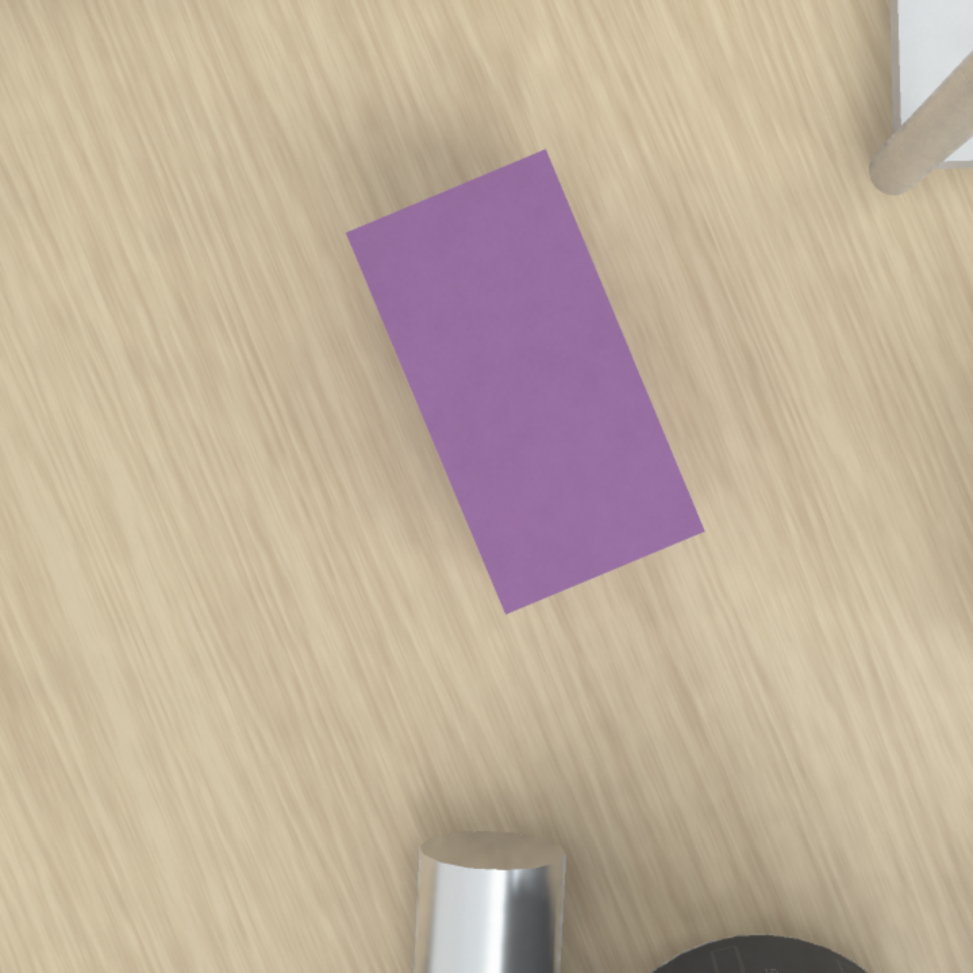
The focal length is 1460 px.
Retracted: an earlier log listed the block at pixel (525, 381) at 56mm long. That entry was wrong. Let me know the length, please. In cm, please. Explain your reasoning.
Depth: about 23.1 cm
Opposite edges: (445, 190), (604, 572)
Apparent span = sqrt((604 - 445)^2 + (572 - 190)^2) = 414 px
Physical span = depth * apparent span / focal length = 23.1 * 414 / 1460 = 6.6 cm
